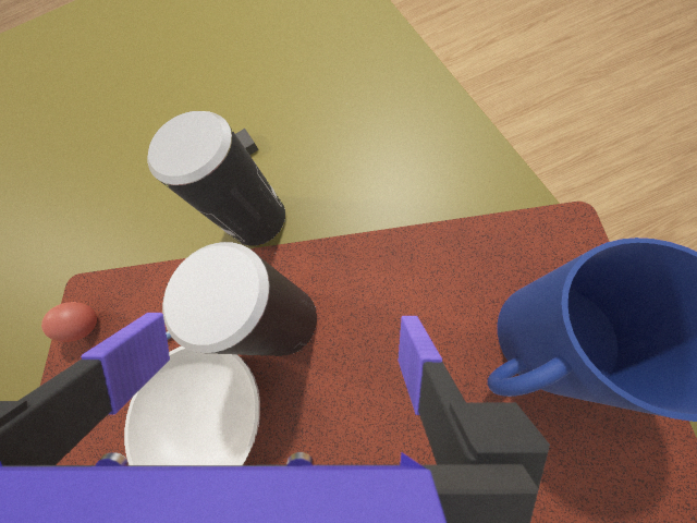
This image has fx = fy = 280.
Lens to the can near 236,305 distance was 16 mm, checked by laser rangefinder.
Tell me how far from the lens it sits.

About 15.8 cm, going by the photo. Is 16 mm a typo?

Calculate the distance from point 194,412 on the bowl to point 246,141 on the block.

roughly 29.6 cm

